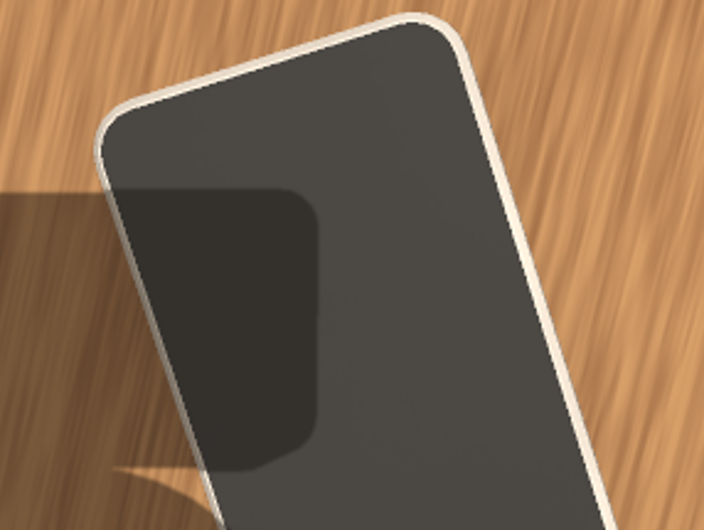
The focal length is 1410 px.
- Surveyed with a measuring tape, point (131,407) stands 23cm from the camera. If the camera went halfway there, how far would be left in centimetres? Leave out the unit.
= 11.5
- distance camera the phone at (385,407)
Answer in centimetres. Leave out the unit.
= 21.7
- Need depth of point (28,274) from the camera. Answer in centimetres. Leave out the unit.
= 22.9
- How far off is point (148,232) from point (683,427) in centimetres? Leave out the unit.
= 8.8
